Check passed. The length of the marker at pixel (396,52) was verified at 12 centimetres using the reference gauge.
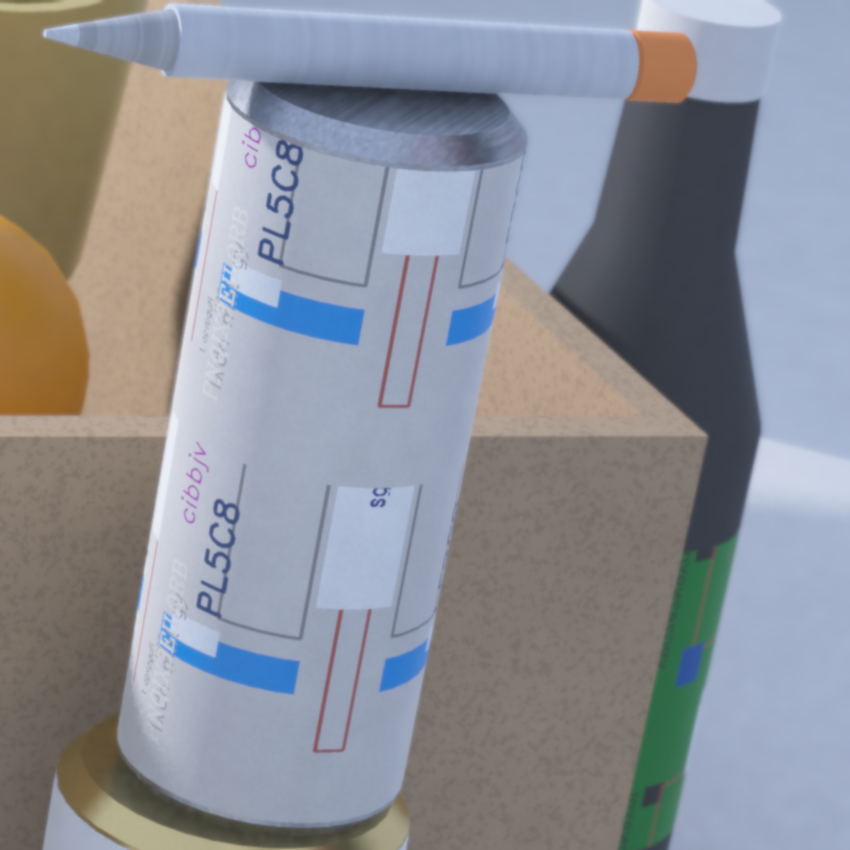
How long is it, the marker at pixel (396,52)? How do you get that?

Actual size = 12.0 cm (from the question)
No estimate is needed, so the answer is 12.0 cm.
